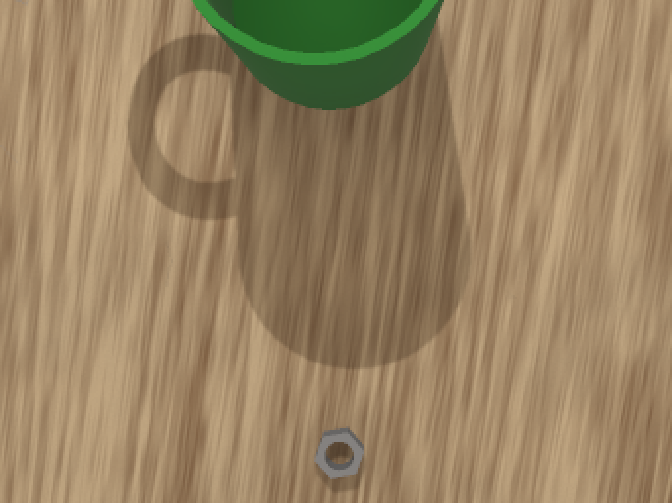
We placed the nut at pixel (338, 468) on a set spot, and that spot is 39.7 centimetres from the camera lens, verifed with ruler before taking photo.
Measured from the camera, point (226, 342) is 40.4 centimetres away.
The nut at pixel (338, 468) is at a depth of 39.7 centimetres.
